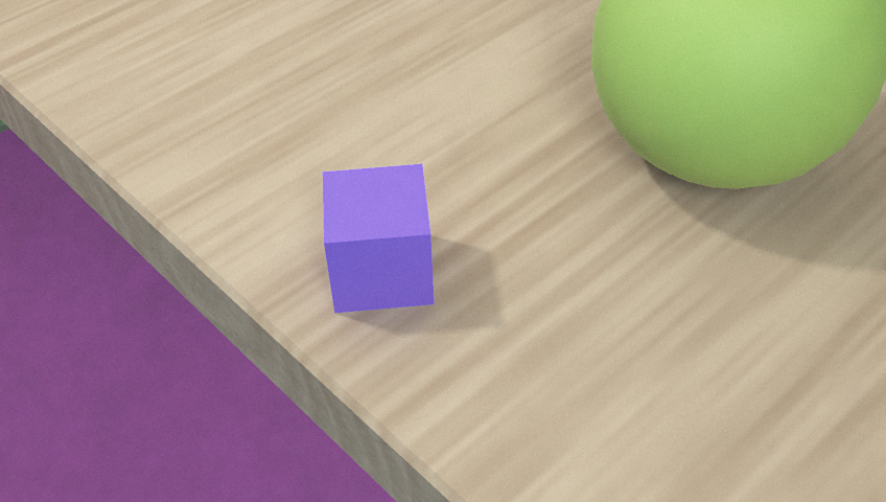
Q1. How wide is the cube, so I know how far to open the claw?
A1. around 1 inch

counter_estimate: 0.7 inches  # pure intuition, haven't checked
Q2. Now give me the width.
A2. around 1 inch

